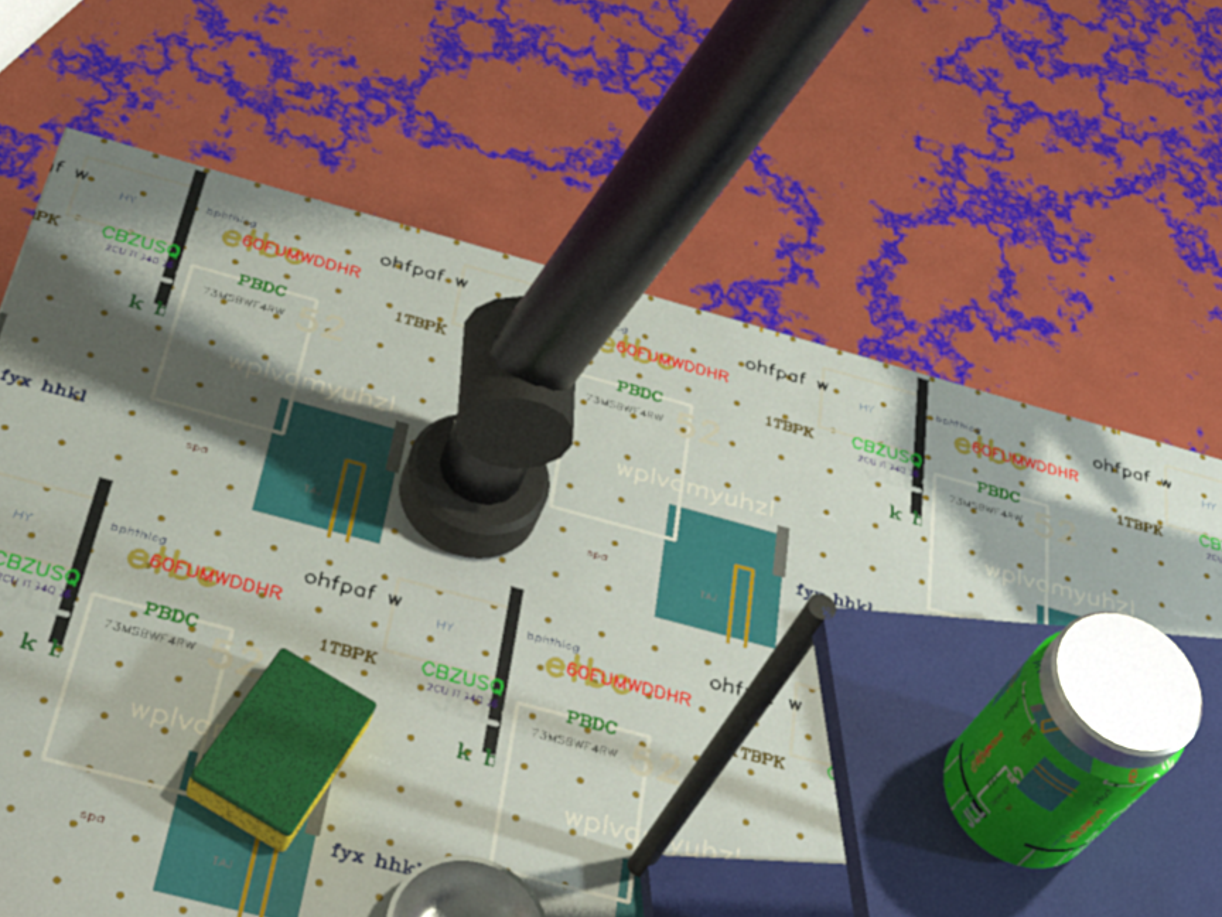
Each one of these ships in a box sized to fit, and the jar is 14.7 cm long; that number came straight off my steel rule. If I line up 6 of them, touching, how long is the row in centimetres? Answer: 88.2
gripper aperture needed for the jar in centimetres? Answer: 8.5
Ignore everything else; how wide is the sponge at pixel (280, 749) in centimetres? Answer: 7.7
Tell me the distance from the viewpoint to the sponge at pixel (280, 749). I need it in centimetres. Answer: 146.7
